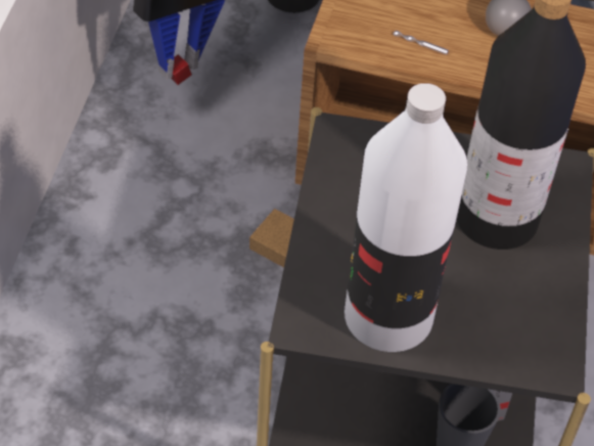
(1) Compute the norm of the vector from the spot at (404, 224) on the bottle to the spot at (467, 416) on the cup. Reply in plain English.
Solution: It's about 0.482m.
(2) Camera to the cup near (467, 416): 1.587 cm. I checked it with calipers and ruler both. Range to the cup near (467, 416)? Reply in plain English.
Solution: About 1.587m, going by the photo. Is 1.587 cm a typo?
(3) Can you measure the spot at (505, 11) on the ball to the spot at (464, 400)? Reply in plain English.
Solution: They're about 0.469m apart.
